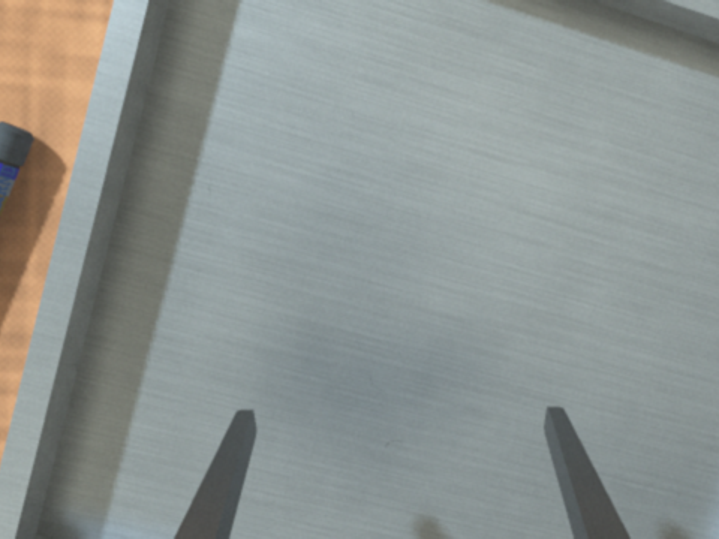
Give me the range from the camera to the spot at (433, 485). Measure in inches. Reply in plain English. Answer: Approximately 6.9 inches.
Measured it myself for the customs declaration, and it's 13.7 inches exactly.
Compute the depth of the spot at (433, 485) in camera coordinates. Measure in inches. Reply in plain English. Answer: Based on your figure, 13.7 inches.
